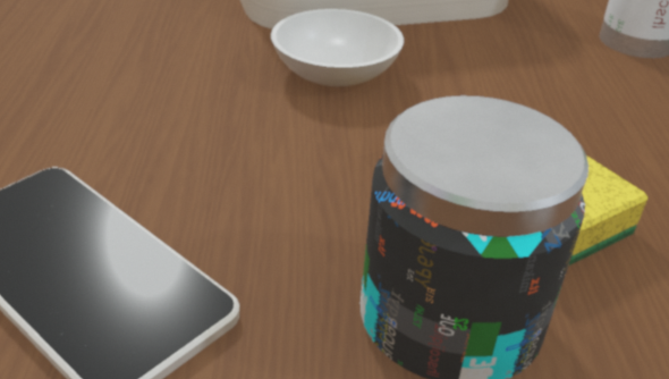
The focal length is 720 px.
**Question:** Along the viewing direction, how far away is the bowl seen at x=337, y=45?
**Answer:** ~0.529 m

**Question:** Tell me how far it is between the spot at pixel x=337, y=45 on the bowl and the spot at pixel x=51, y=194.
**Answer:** ~0.243 m

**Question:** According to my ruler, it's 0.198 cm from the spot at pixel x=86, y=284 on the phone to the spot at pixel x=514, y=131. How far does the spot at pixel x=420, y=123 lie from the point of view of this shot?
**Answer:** ~0.279 m

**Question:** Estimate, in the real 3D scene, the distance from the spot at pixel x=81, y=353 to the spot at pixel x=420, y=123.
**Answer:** ~0.166 m

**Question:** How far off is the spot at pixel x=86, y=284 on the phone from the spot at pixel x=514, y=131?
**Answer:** About 0.198 m, going by the photo. Is 0.198 cm a typo?

